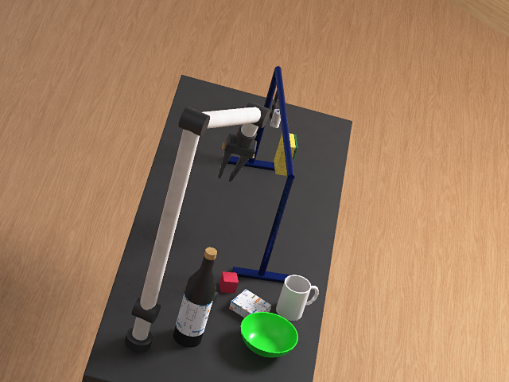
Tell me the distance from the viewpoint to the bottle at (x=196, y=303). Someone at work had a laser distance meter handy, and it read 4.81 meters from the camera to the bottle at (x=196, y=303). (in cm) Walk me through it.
Distance from the camera: about 481.0 cm (as stated)
Answer: 481.0 cm
